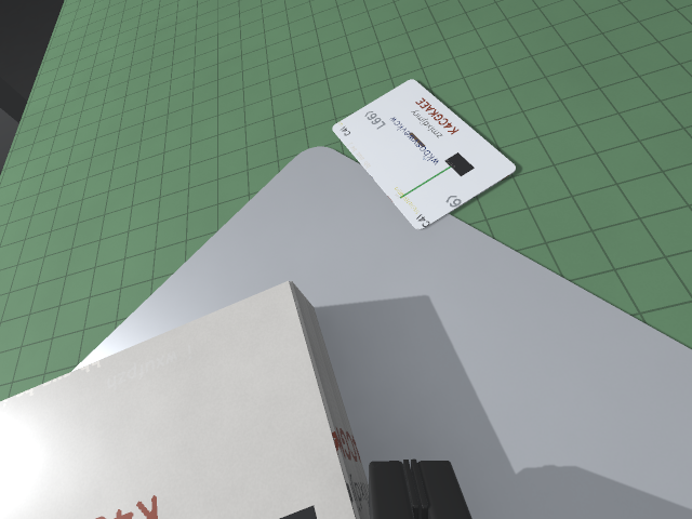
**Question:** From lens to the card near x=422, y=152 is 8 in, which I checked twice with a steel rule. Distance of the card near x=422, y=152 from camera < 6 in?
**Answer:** No

